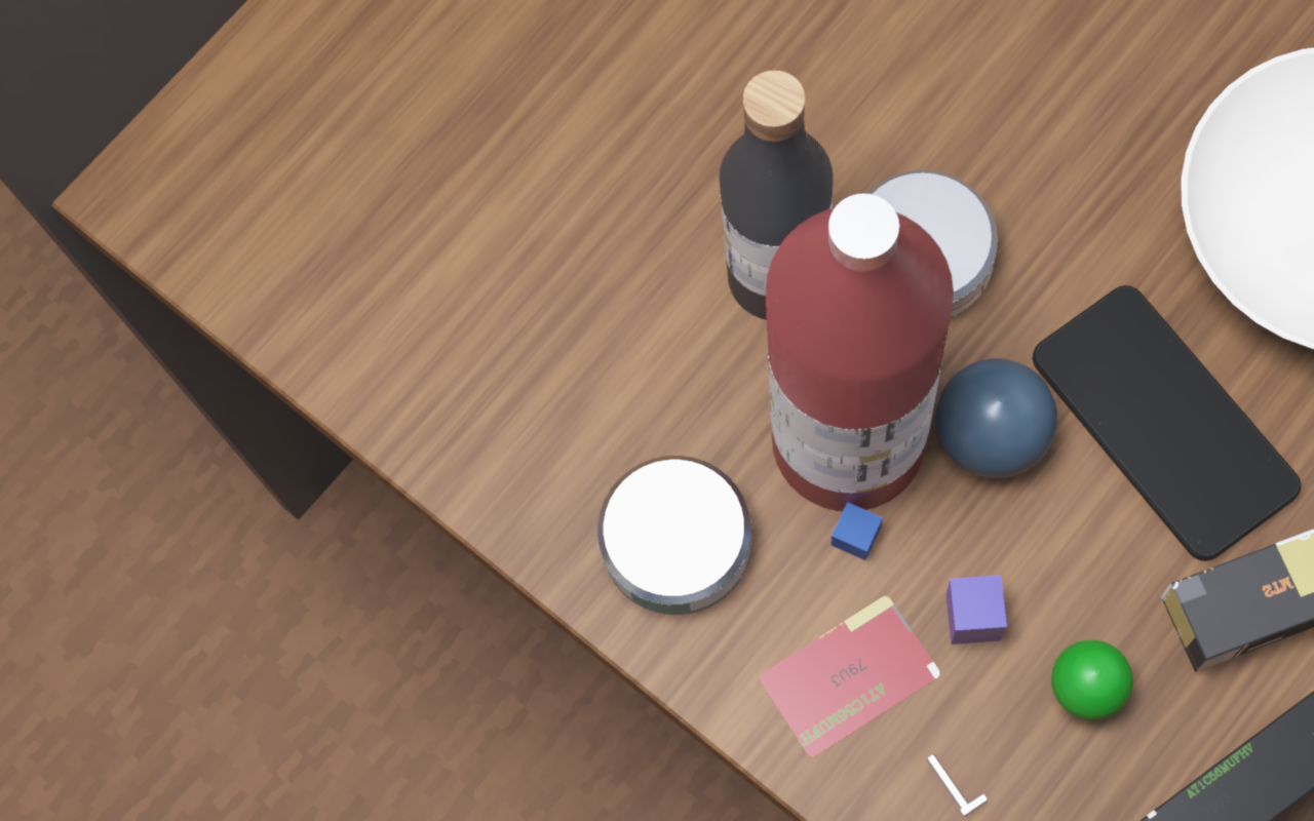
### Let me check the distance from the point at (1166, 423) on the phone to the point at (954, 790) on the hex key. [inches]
9.5

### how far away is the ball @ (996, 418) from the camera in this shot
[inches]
45.7

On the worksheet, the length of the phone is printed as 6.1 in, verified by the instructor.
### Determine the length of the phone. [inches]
6.1

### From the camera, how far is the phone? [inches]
47.7

